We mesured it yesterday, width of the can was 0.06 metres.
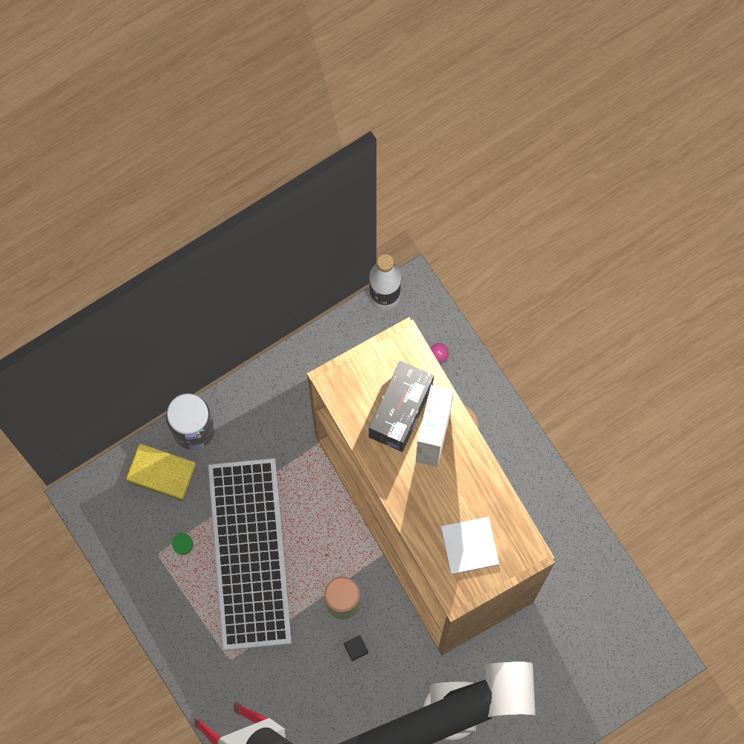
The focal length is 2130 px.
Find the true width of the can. 0.06 metres.
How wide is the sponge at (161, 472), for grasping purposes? Around 0.07 metres.
